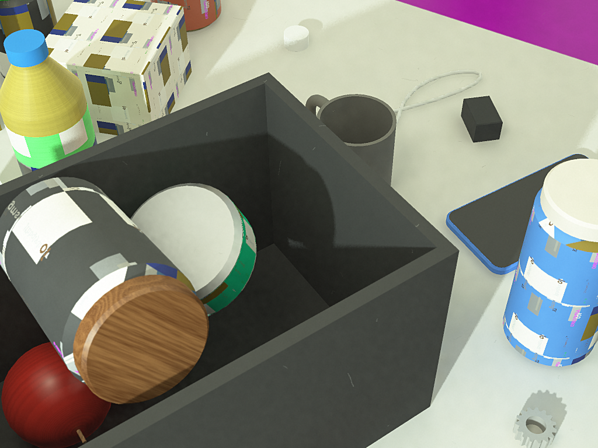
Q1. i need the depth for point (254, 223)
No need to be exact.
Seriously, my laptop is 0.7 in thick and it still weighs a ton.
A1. 27 in

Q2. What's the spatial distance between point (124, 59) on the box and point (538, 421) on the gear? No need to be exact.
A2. 18 in

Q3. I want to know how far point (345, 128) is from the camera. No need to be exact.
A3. 29 in

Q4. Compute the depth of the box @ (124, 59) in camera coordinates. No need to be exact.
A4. 30 in

